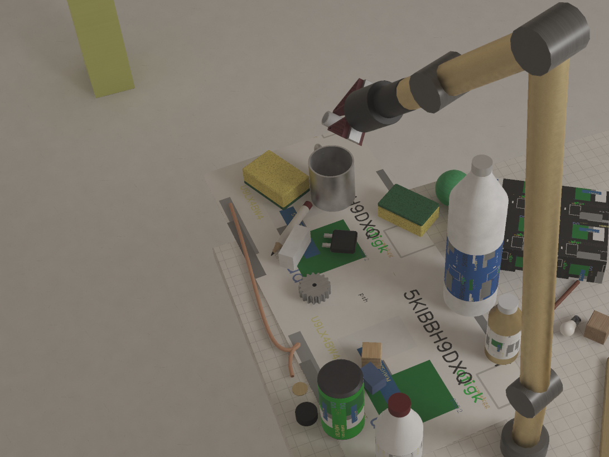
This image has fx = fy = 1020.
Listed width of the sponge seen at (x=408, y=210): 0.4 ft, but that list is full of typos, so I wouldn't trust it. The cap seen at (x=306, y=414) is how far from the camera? about 5.1 ft
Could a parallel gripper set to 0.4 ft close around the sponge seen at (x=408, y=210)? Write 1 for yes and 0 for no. 1
